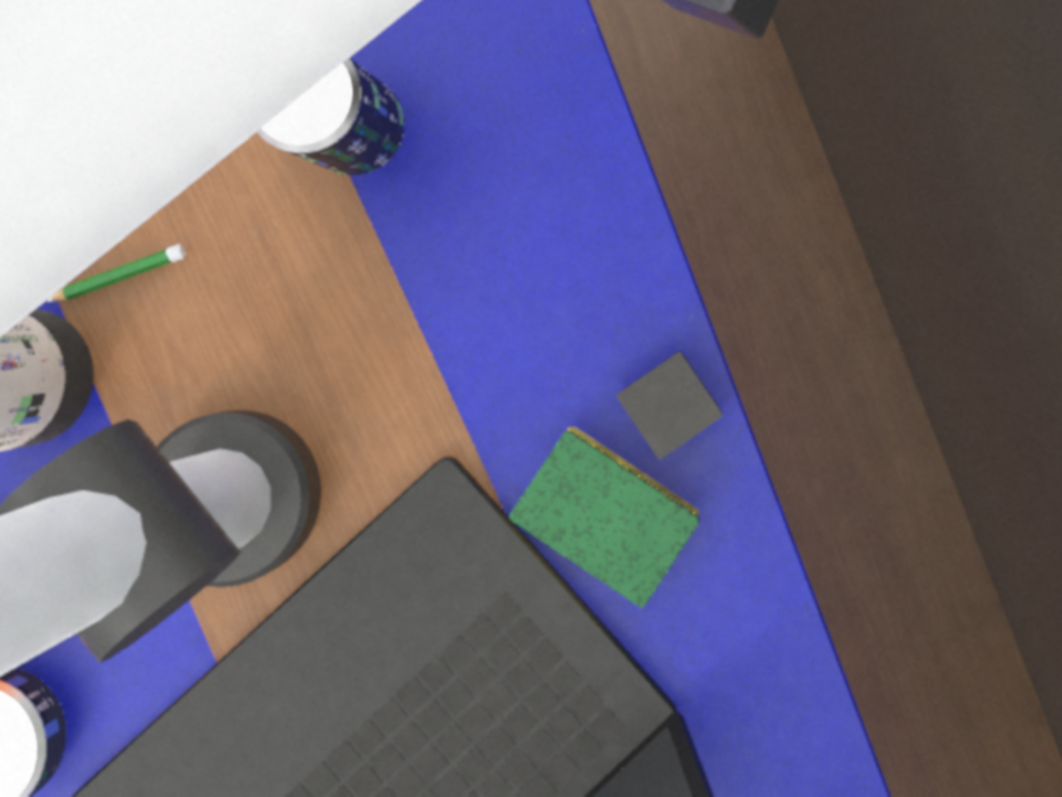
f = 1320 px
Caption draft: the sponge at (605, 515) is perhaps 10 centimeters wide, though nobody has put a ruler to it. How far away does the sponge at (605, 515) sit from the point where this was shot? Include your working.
Real size ≈ 6.8 cm
Edge pixels: (574, 563), (637, 469)
Size in the image = √((637 − 574)² + (563 − 469)²) = 113 px
Distance = focal length × real size / size in the image = 1320 × 6.8 / 113 = 79.4 cm
